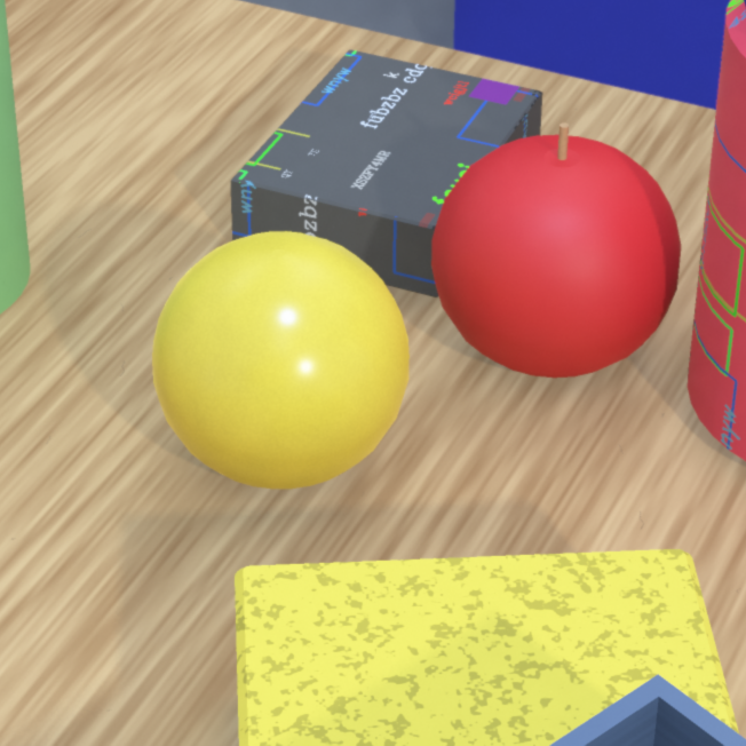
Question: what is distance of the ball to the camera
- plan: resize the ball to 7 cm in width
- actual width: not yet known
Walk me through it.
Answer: Physical size ≈ 6.5 cm
Edges: (152, 360), (409, 360)
Apparent size = 409 - 152 = 257 px
Focal length ≈ 2330 px
Depth = focal length · physical size / apparent size = 2330 · 6.5 / 257 = 58.9 cm
